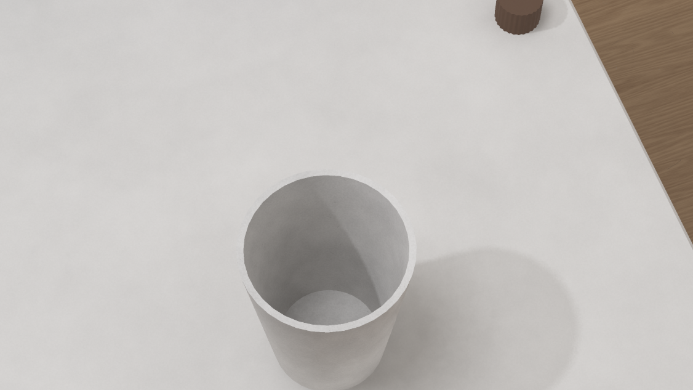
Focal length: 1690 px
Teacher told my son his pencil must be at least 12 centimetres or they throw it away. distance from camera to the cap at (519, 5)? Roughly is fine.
~86 centimetres
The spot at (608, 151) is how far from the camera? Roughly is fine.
~84 centimetres
